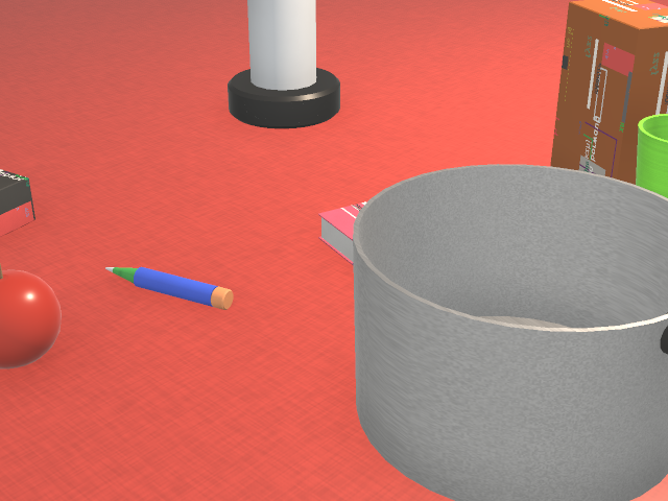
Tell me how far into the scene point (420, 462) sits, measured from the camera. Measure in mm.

505

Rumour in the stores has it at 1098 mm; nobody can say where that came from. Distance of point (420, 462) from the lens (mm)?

505

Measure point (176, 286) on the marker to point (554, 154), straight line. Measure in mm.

380

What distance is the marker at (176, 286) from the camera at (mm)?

678

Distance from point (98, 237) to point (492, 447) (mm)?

418

